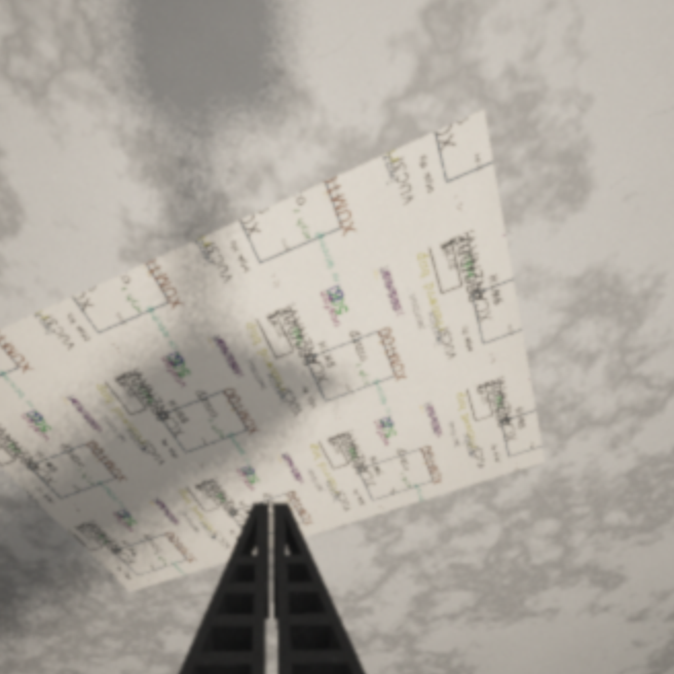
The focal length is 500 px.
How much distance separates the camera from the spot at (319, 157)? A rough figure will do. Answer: 21 cm
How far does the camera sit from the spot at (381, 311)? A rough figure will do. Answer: 25 cm
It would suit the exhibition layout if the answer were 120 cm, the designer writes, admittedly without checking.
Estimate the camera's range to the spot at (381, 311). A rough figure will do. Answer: 25 cm
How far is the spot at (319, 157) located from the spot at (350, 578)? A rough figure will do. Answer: 29 cm
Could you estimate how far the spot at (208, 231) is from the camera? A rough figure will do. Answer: 22 cm
